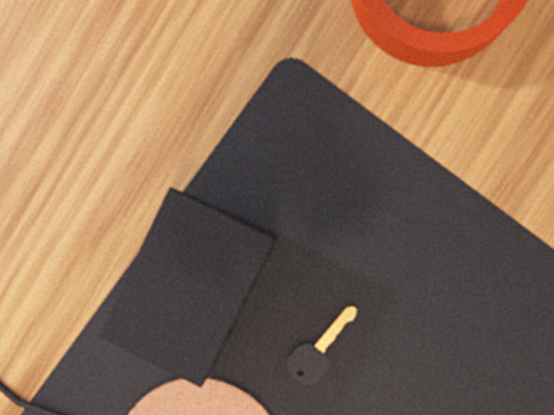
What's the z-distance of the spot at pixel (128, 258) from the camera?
12 inches
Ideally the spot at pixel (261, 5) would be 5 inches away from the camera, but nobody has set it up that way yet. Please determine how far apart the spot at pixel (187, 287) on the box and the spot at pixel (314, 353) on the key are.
3 inches
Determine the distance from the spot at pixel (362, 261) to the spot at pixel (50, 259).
7 inches
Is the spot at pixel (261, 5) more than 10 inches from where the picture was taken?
Yes
